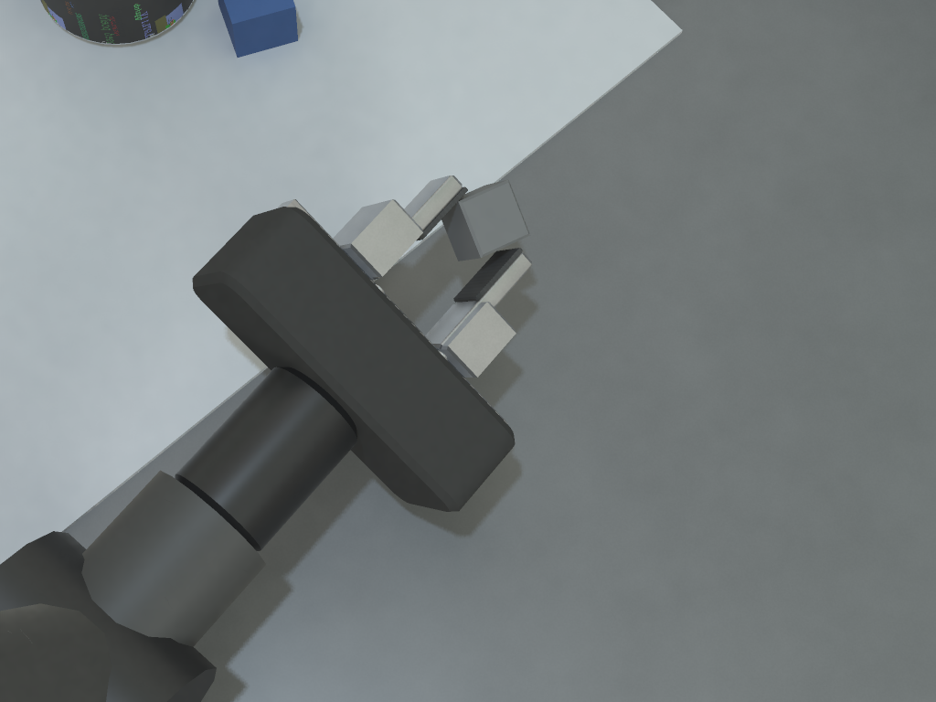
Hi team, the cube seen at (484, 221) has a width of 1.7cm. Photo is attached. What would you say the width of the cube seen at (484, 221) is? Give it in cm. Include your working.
Physical size ≈ 1.7 cm, as given
So the width is 1.7 cm.
